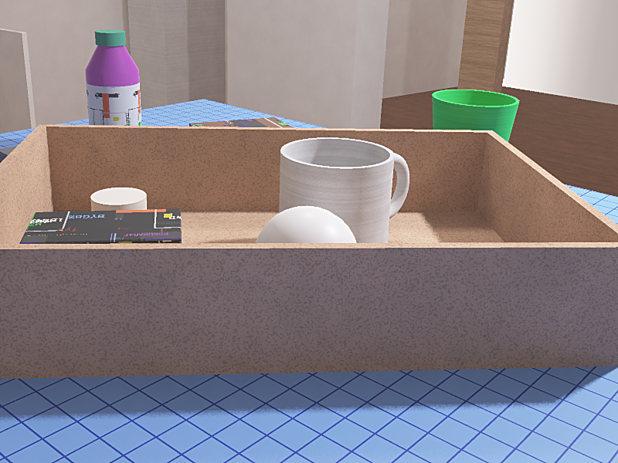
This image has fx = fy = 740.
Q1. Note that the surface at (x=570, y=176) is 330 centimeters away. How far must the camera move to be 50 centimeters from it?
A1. 280 centimeters

